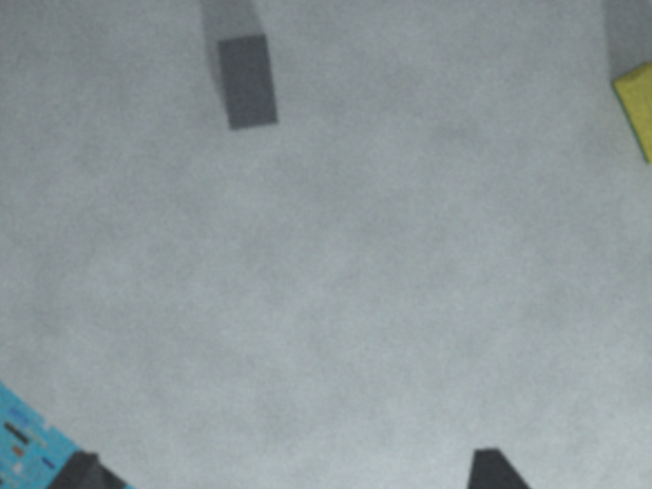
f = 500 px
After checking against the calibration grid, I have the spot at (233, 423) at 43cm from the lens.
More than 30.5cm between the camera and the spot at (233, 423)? yes
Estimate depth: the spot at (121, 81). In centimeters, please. approx. 37.7cm
